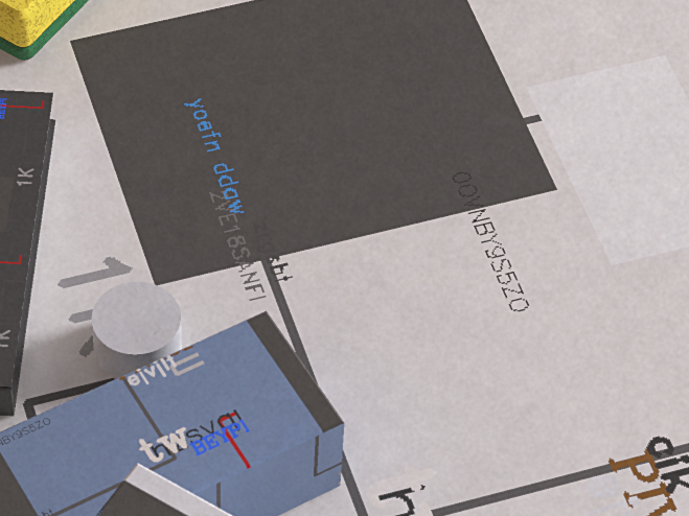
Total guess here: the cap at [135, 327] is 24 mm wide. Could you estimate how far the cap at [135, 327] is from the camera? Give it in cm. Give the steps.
Physical span ~ 2.9 cm
Edges: (93, 342), (176, 304)
Apparent span = sqrt((176 - 93)**2 + (342 - 304)**2) = 91 px
Focal length ~ 2540 px
Depth = focal length * physical span / apparent span = 2540 * 2.9 / 91 = 80.9 cm
